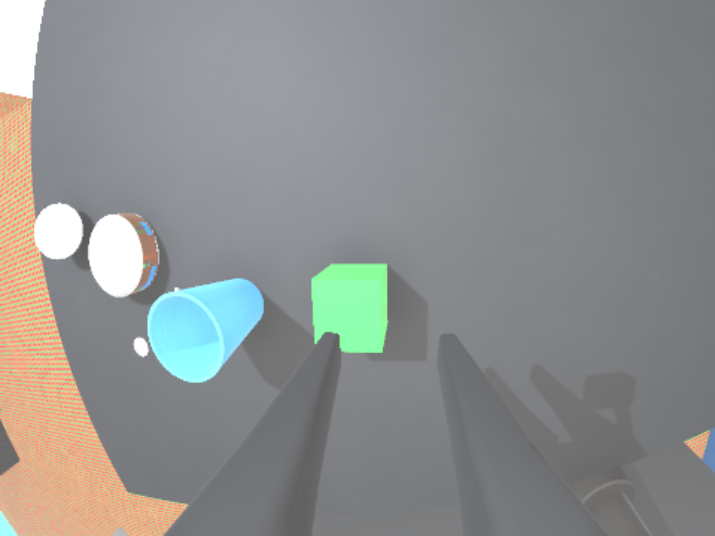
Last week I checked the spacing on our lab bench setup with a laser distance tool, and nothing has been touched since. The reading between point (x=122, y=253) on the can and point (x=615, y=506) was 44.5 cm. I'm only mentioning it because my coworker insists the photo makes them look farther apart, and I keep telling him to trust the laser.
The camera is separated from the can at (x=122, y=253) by 23.8 cm.
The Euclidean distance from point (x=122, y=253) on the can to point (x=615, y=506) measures 44.5 cm.
